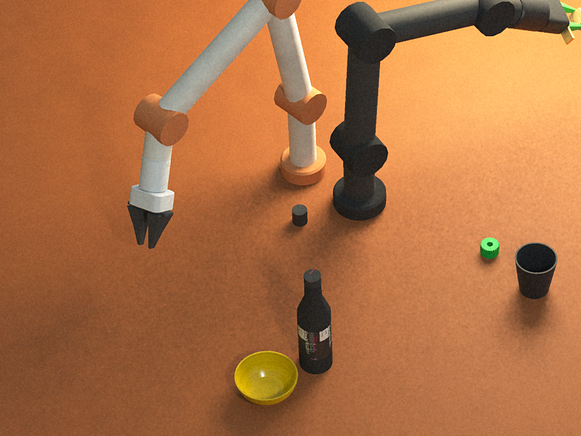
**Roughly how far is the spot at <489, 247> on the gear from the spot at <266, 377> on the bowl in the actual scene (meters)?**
0.5

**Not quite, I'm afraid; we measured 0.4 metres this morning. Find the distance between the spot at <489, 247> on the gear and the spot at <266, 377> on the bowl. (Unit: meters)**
0.4

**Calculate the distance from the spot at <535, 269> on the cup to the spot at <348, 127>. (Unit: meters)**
0.3

